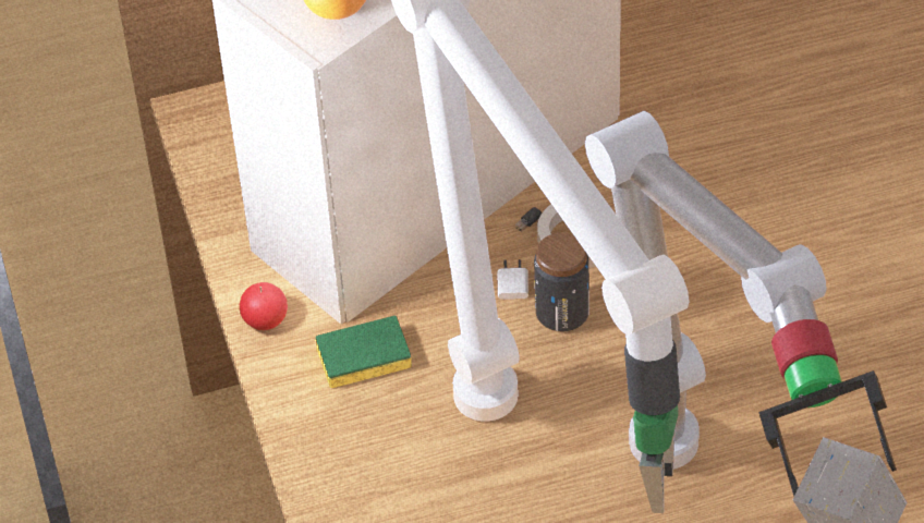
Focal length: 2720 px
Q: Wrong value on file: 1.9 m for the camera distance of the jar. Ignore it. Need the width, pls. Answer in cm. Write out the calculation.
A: Depth ≈ 346.6 cm
Endpoints: (535, 281), (588, 281)
Span in the image = 588 - 535 = 53 px
True span = depth · span in the image / focal length = 346.6 · 53 / 2720 = 6.8 cm
